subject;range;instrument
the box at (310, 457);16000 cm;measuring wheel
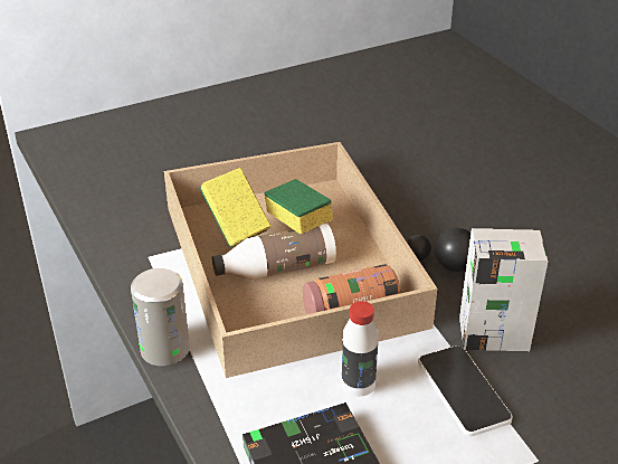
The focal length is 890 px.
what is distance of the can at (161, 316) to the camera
~115.1 cm.

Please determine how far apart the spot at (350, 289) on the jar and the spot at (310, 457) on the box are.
~26.4 cm.

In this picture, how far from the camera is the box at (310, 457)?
About 105.7 cm, going by the photo. Is 16000 cm a typo?

